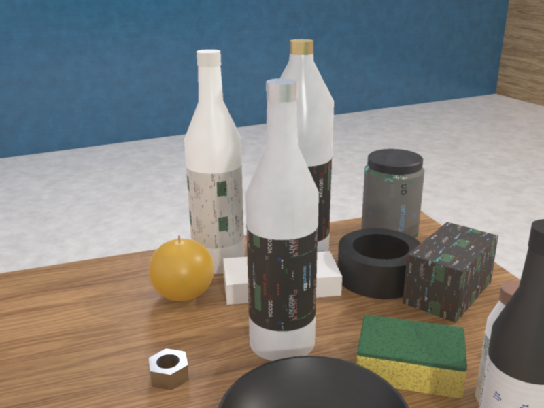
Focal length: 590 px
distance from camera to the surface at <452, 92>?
185 in.
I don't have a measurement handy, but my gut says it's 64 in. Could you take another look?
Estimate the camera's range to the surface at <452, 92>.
185 in.
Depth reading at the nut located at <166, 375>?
24 in.
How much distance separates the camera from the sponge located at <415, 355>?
23 in.
